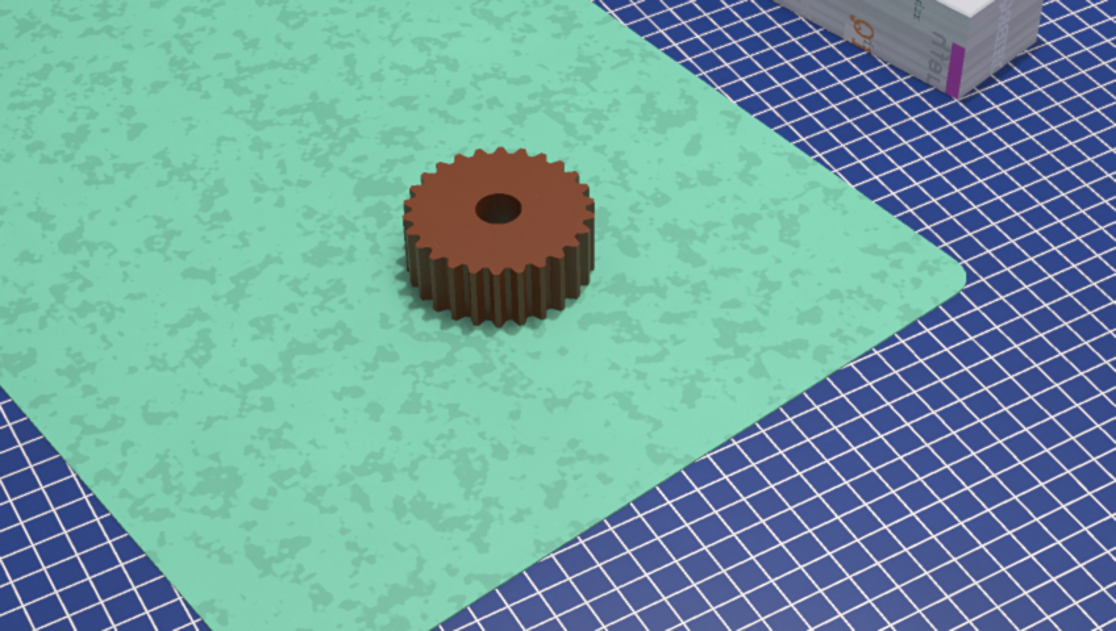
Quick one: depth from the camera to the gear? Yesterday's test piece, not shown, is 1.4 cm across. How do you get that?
True span ≈ 5.9 cm
Edge pixels: (404, 237), (594, 237)
Span in pixels = 594 - 404 = 190 px
Focal length ≈ 2100 px
Distance = focal length · true span / span in pixels = 2100 · 5.9 / 190 = 65.2 cm
